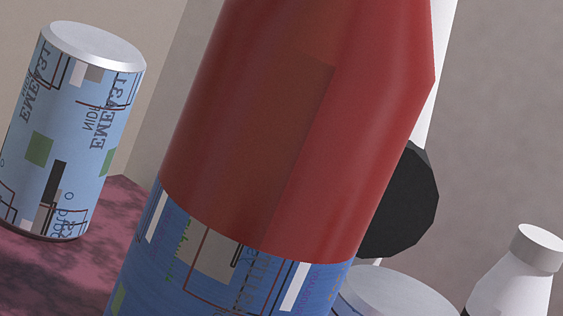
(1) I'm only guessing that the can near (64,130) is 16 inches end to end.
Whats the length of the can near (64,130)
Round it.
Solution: 5 inches
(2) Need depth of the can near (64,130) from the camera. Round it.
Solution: 30 inches
